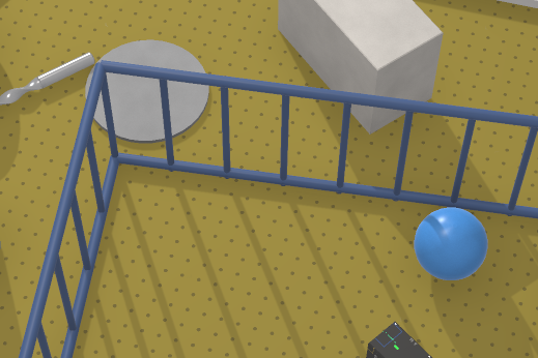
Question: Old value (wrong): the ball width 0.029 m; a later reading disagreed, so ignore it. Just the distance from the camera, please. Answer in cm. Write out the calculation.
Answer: Physical size ≈ 5.6 cm
Endpoints: (425, 218), (477, 270)
Apparent size = √((477 - 425)² + (270 - 218)²) = 74 px
Focal length ≈ 1460 px
Distance = focal length × physical size / apparent size = 1460 × 5.6 / 74 = 110.5 cm
